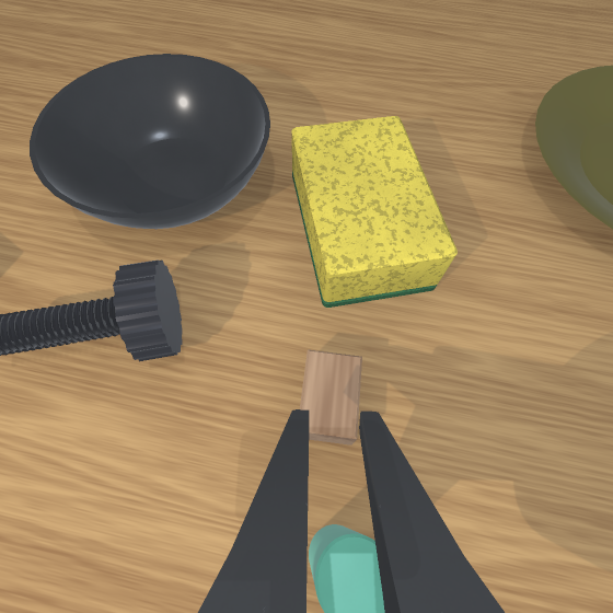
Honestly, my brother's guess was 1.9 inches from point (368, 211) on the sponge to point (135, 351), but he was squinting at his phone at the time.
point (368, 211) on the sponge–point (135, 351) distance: 5.3 inches
